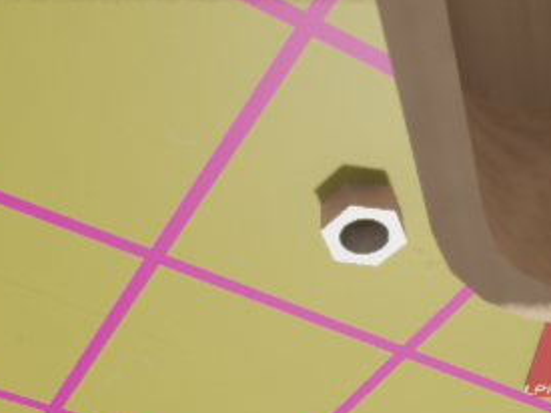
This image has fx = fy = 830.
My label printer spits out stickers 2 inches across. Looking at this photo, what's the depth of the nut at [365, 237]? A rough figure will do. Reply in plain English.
Along the camera's viewing axis, the nut at [365, 237] is 6 inches out.

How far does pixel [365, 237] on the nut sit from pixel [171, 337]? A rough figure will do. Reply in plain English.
The 3D distance between pixel [365, 237] on the nut and pixel [171, 337] comes to 2 inches.

